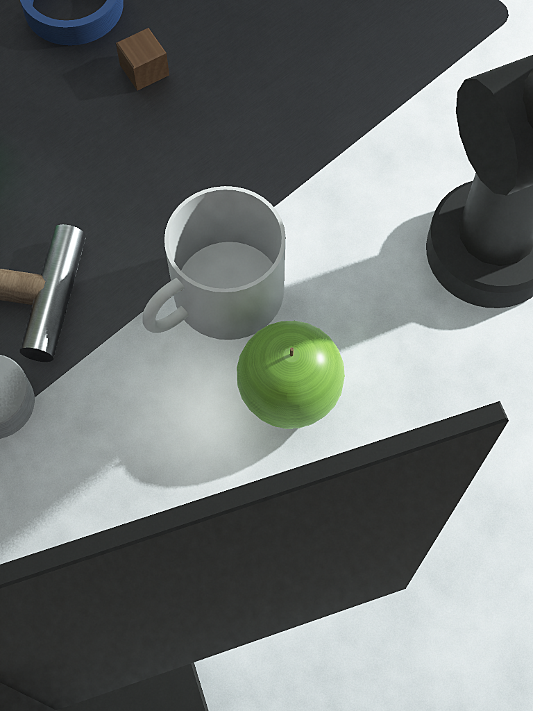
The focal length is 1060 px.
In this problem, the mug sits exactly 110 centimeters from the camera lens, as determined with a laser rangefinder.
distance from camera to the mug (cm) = 110
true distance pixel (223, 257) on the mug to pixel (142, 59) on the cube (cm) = 24.5
